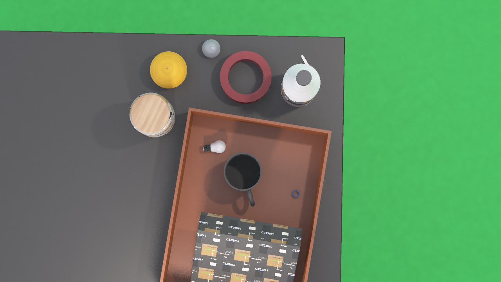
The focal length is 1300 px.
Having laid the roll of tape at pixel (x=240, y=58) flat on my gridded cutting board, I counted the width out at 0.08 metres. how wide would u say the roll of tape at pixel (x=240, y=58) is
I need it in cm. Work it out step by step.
Actual size ≈ 8.0 cm (from the question)
So the width is 8.0 cm.
